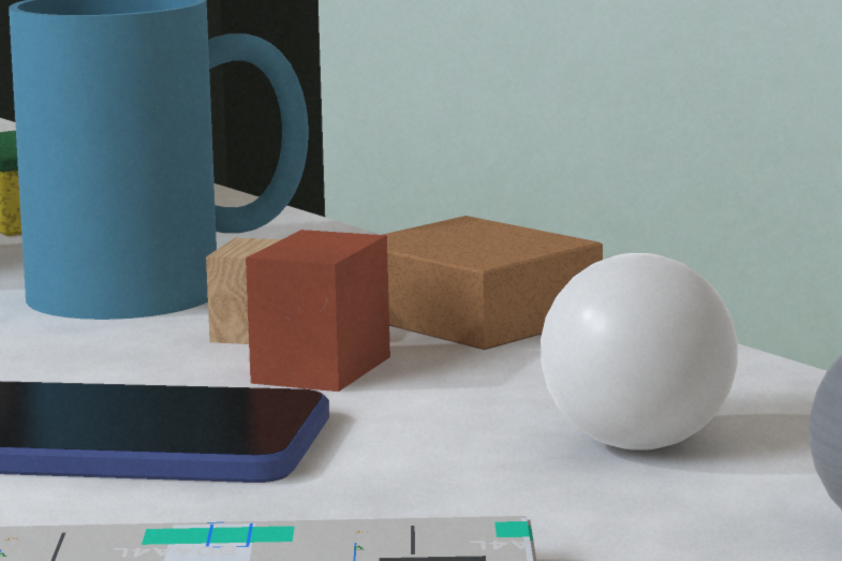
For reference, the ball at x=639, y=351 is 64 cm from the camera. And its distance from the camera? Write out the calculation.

Depth ≈ 64.0 cm (from the question)
There's nothing to calculate: the depth is 64.0 cm.
